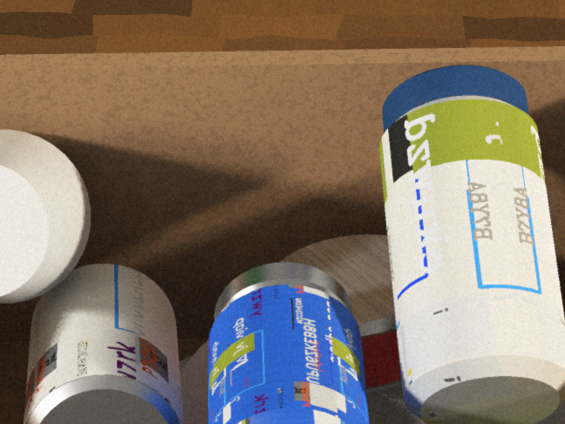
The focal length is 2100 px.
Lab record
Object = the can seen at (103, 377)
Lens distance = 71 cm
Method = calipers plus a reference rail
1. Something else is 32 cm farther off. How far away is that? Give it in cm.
103 cm
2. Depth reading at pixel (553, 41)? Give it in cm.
about 232.3 cm
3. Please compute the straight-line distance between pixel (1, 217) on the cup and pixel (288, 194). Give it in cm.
about 15.5 cm
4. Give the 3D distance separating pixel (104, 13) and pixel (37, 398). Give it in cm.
about 167.3 cm
